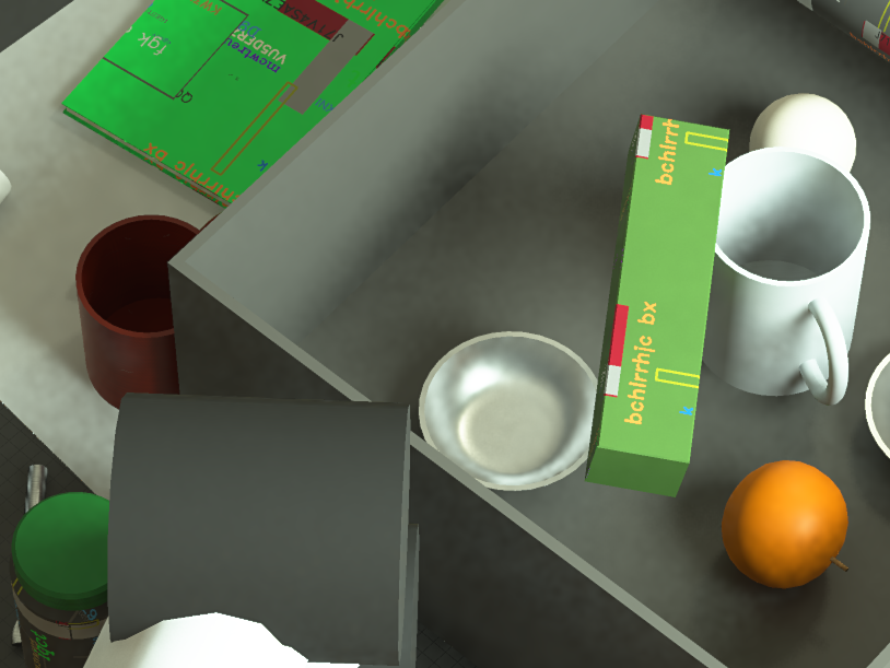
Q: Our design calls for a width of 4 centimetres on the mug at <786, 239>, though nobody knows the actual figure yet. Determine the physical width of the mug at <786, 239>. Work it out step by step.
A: Distance from the camera ≈ 217.0 cm
Endpoints: (714, 262), (859, 283)
Span in the image = √((859 - 714)² + (283 - 262)²) = 147 px
Focal length ≈ 4280 px
Actual span = distance from the camera × span in the image / focal length = 217.0 × 147 / 4280 = 7.5 cm
